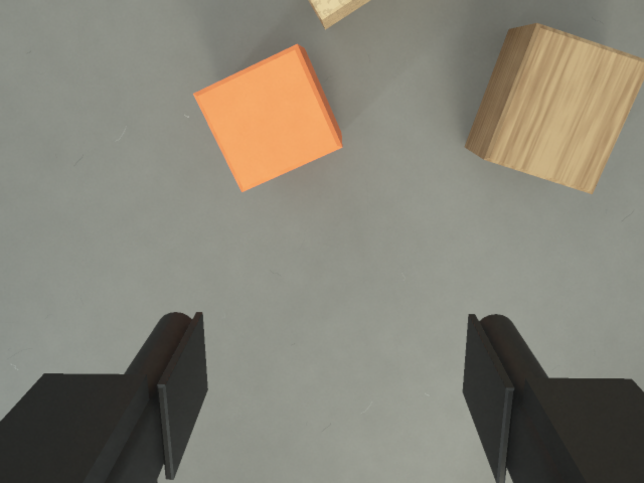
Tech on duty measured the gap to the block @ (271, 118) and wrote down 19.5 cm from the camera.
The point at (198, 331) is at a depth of 15.1 cm.
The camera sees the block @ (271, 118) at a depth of 19.5 cm.
